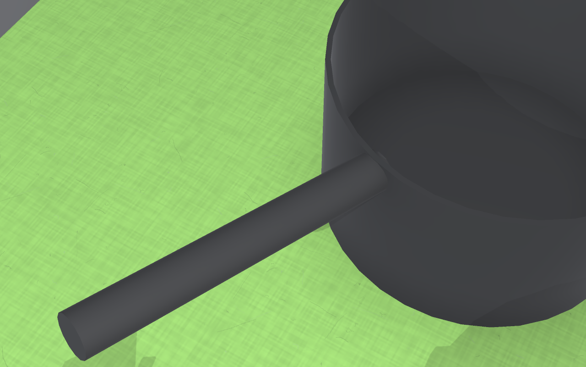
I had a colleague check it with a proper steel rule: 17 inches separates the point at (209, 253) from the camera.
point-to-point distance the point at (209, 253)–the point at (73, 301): 7 inches
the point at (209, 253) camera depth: 17 inches
